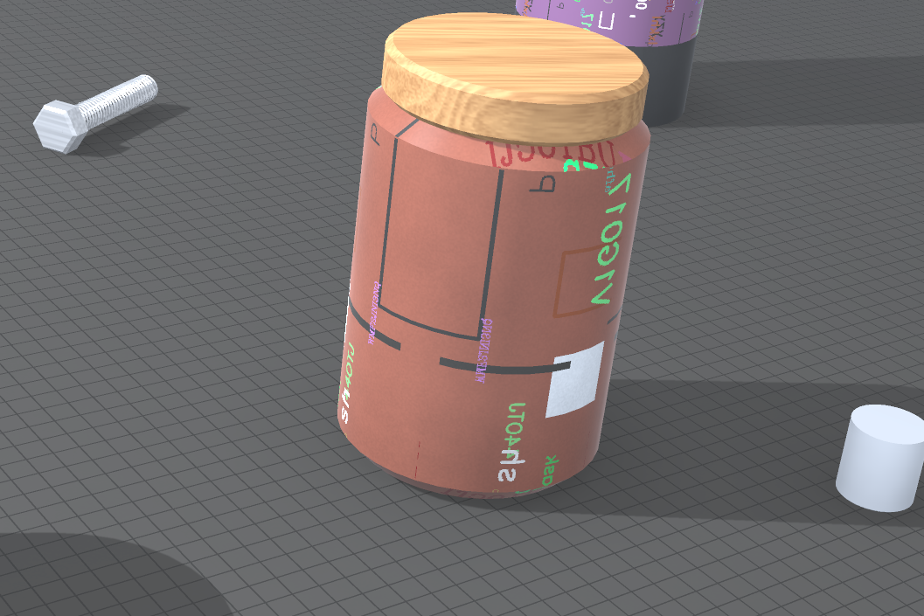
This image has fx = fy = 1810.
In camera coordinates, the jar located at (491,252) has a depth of 49 cm.
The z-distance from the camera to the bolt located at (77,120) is 73 cm.
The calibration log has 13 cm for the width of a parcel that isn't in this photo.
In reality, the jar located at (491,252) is 8 cm wide.
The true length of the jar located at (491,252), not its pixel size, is 14 cm.
